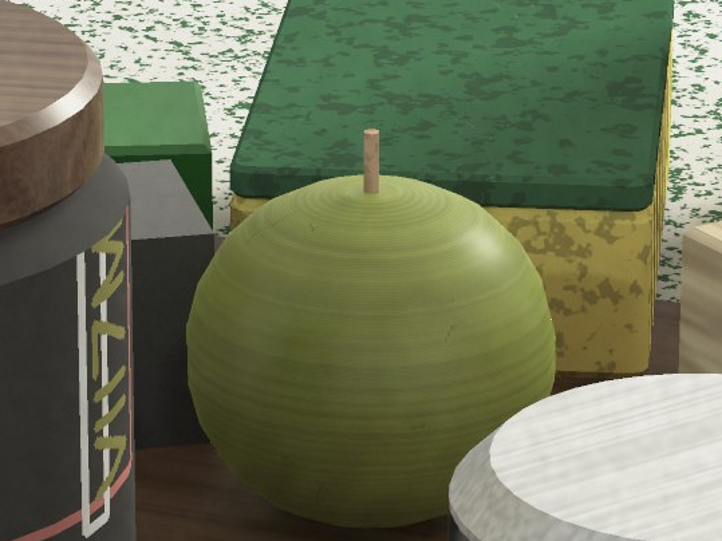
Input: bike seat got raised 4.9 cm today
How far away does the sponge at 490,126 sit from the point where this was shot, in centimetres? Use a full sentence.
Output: The z-distance from the camera to the sponge at 490,126 is 88.2 cm.
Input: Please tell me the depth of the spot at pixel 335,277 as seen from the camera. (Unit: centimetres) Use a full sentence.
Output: The spot at pixel 335,277 has a depth from the camera of 78.1 cm.
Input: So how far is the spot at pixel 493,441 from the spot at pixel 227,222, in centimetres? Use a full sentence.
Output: In the real scene, the spot at pixel 493,441 and the spot at pixel 227,222 are separated by 45 cm, point to point.
